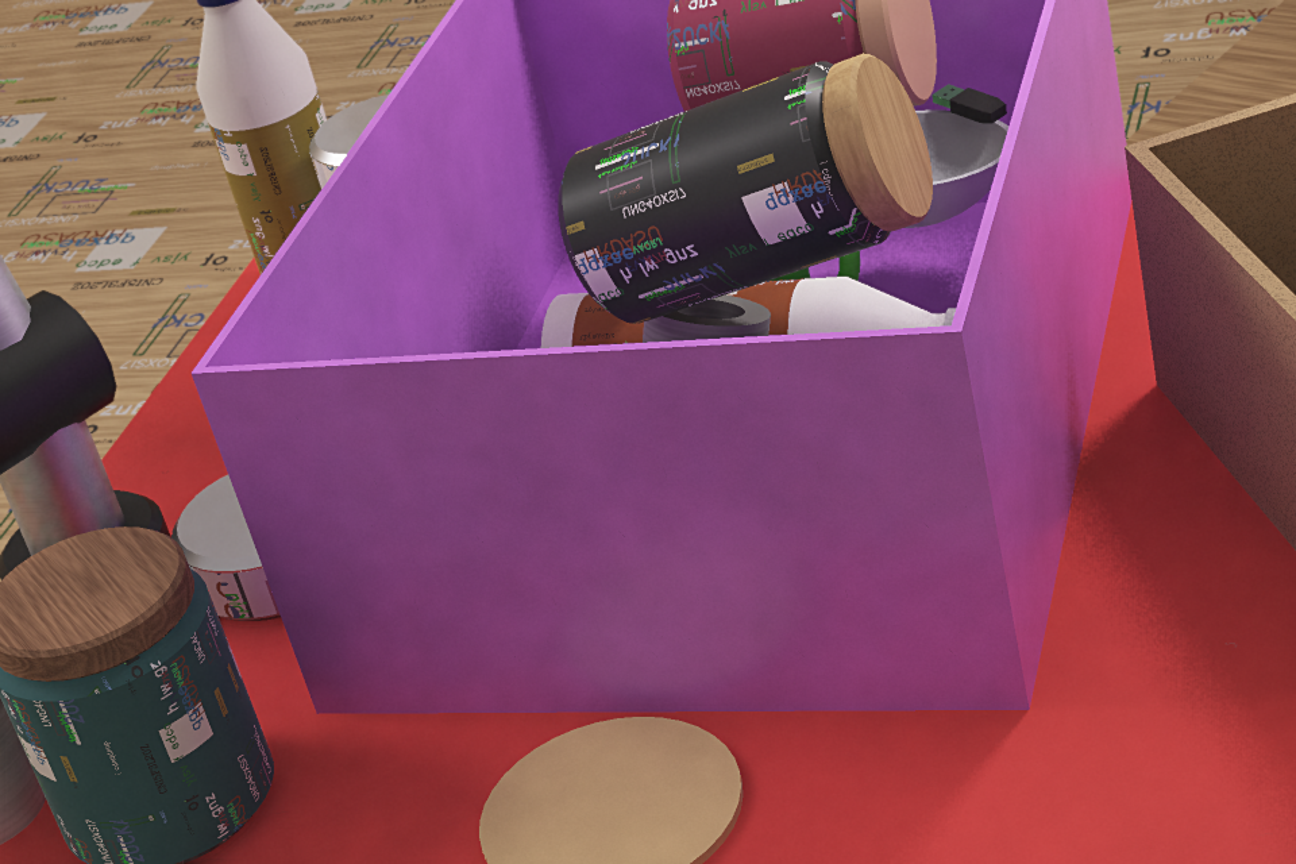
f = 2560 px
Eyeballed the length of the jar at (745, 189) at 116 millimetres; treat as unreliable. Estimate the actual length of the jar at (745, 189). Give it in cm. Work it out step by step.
Distance from the camera: about 103.9 cm
Edges: (566, 246), (921, 128)
Apparent size = sqrt((921 - 566)^2 + (246 - 128)^2) = 374 px
Real size = distance from the camera * apparent size / focal length = 103.9 * 374 / 2560 = 15.2 cm
